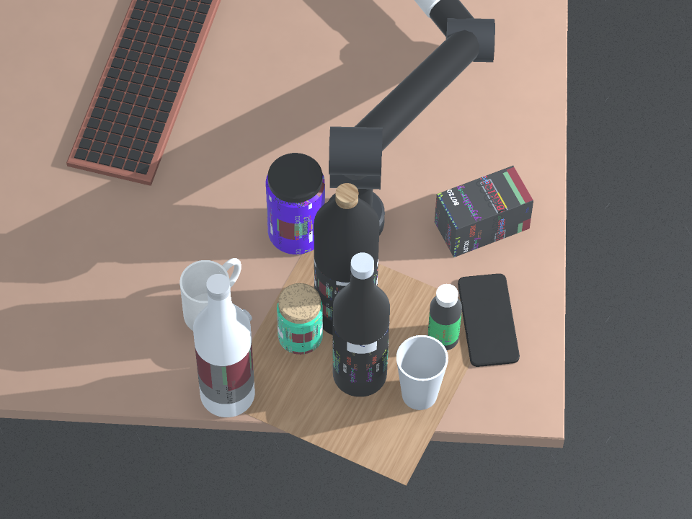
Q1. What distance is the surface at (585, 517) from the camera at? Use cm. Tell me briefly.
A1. That's 389 centimetres.

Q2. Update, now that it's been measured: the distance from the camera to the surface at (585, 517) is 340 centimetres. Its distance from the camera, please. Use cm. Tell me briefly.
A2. That's 340 centimetres.

